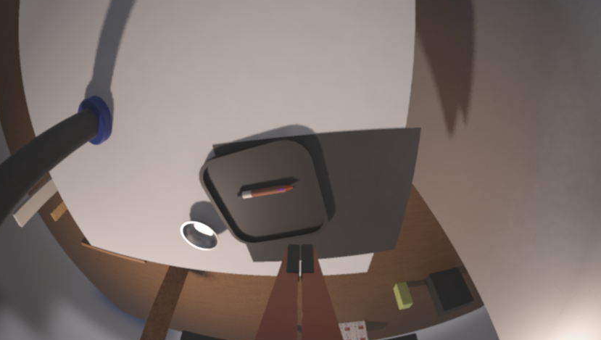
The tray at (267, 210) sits 361 millimeters from the camera.
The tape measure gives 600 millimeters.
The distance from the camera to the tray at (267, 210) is 600 millimeters.
